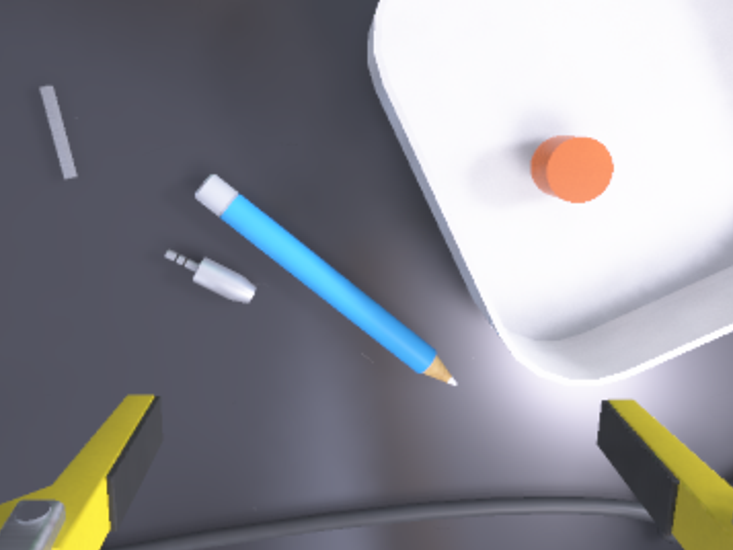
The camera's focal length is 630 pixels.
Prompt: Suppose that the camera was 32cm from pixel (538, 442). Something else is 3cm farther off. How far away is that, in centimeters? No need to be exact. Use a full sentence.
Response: It works out to 35cm.

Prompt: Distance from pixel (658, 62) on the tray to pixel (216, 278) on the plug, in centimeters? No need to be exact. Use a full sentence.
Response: The vector from pixel (216, 278) on the plug to pixel (658, 62) on the tray has a length of 22cm.

